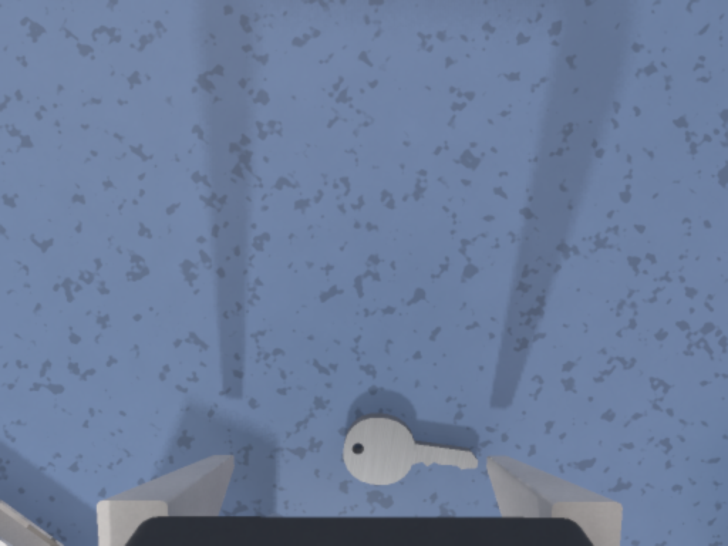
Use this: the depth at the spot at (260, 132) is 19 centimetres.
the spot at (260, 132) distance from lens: 19 centimetres
